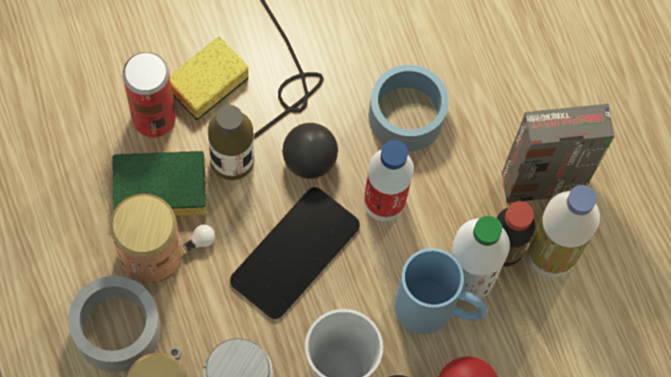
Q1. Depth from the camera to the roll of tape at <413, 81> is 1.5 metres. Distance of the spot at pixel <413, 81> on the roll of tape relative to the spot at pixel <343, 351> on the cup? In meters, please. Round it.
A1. About 0.3 metres.

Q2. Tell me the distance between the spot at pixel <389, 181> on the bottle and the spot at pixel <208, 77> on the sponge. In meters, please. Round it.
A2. About 0.2 metres.

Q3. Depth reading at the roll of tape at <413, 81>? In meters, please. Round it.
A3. 1.5 metres.

